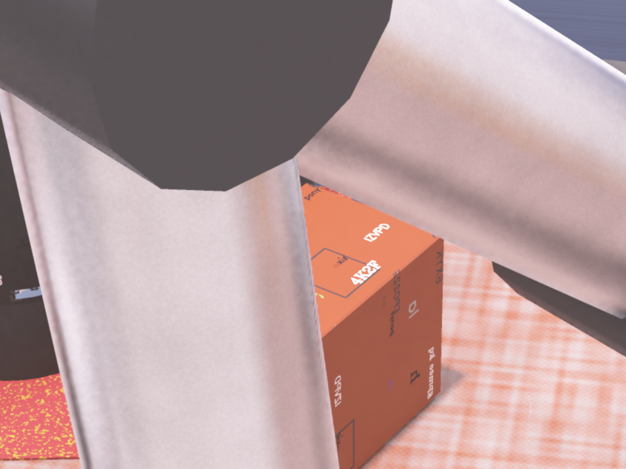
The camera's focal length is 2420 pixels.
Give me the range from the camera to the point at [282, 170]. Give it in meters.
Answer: 0.517 m
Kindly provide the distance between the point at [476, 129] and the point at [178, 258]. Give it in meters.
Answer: 0.091 m
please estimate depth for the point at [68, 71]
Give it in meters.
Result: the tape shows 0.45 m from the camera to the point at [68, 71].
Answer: 0.45 m
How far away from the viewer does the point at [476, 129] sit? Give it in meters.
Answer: 0.563 m
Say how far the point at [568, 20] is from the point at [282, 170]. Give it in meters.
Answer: 0.93 m
